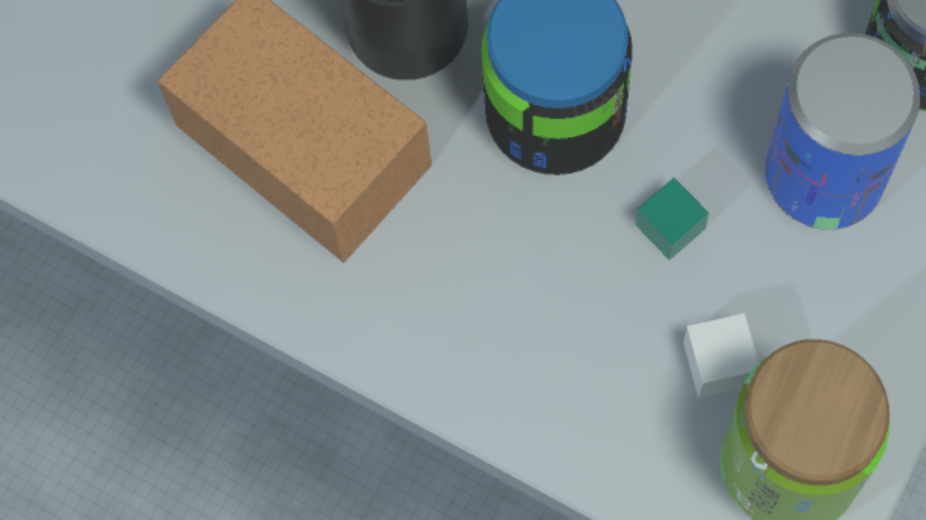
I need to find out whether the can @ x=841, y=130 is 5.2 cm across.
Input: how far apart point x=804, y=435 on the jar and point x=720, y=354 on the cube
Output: 11.3 cm
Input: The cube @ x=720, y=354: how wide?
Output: 3.3 cm
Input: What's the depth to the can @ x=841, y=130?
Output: 101.6 cm
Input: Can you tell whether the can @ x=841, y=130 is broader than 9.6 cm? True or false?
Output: False
